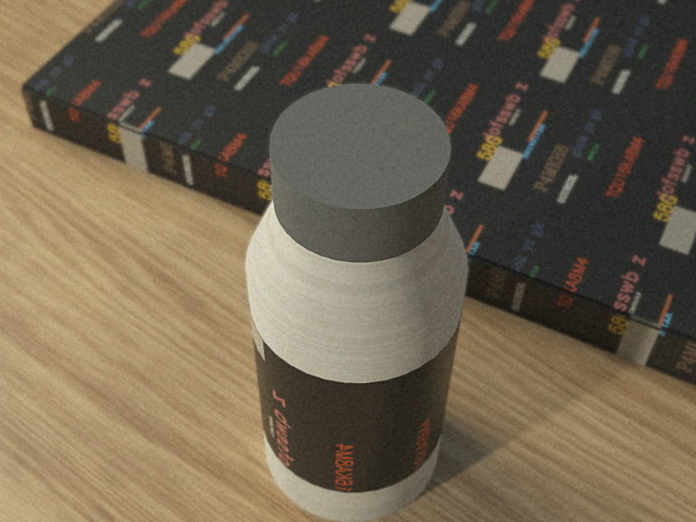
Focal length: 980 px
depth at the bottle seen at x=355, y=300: 16.7 cm
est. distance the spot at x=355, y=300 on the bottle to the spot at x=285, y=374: 2.7 cm
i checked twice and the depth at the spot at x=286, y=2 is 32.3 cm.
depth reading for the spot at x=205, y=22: 31.6 cm
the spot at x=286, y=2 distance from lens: 32.3 cm
